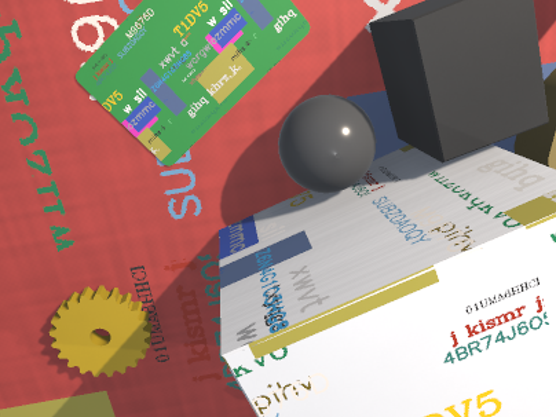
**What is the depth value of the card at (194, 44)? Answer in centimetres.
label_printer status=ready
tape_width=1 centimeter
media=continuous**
around 19.9 centimeters

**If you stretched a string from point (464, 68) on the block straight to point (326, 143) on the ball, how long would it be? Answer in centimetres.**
around 5.3 centimeters

